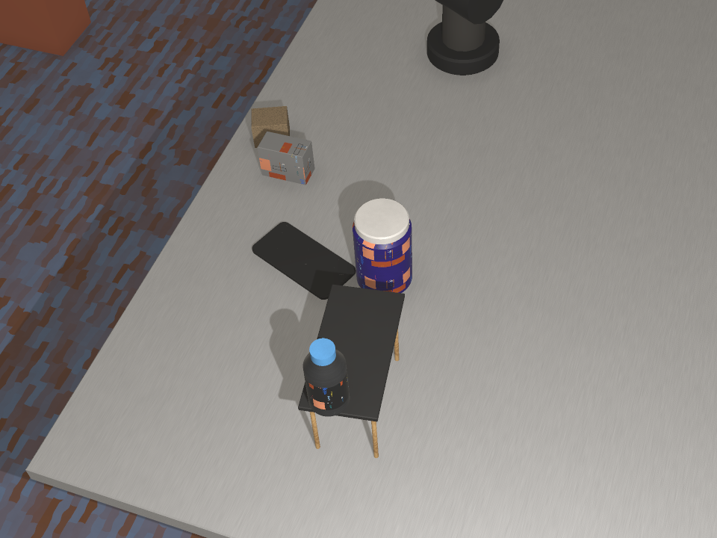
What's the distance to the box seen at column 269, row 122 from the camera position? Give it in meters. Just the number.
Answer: 1.69
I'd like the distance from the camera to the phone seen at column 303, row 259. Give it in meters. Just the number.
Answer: 1.55
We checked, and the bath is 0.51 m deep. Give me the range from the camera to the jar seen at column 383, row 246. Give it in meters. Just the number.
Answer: 1.41
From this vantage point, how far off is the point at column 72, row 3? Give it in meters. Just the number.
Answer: 2.95
